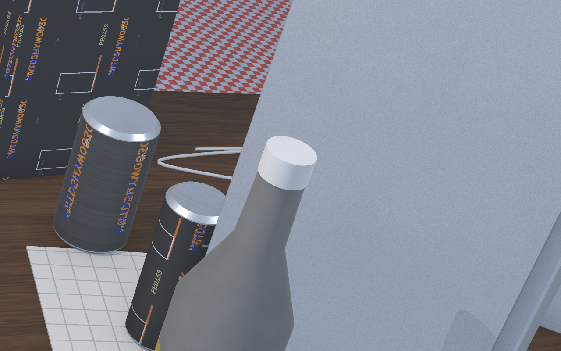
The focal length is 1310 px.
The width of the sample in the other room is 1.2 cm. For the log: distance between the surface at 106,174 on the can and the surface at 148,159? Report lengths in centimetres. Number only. 3.8
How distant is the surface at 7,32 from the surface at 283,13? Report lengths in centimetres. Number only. 280.4
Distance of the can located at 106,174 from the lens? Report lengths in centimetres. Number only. 107.1
